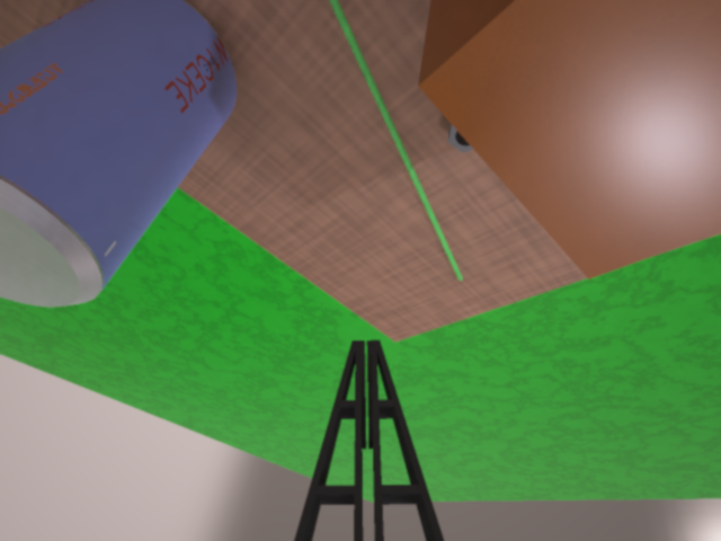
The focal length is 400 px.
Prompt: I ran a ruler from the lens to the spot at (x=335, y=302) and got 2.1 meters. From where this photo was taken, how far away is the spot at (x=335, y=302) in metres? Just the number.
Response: 2.1

